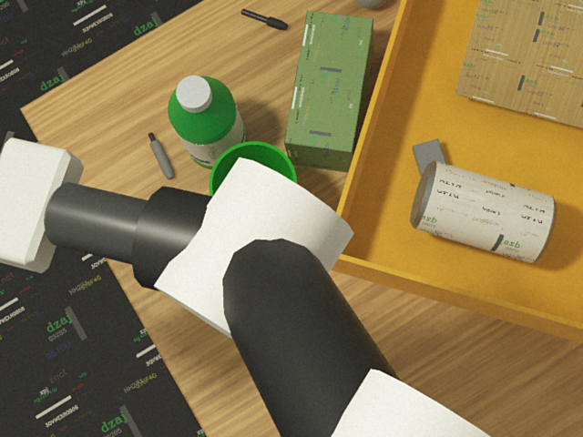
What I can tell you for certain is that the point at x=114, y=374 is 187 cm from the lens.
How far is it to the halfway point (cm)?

Going by the figure you gave, it's 93.5 cm.

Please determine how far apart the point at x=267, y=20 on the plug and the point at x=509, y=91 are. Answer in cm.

Straight line: 25.8 cm.

